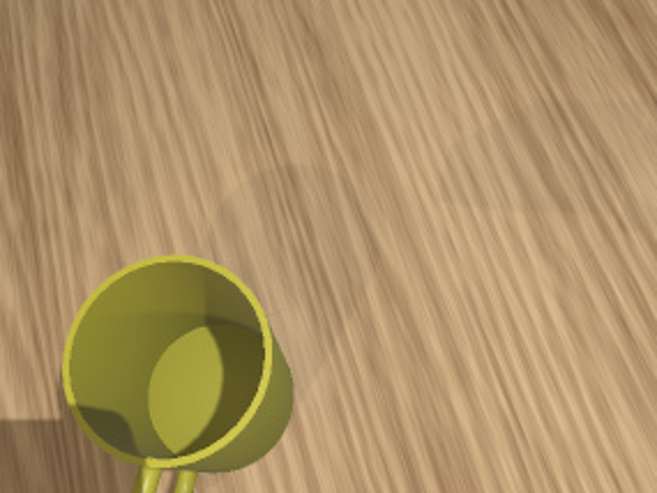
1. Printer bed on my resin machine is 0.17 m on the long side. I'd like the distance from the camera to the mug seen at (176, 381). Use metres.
Somewhere near 0.324 m.
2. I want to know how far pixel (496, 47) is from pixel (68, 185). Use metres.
0.298 m
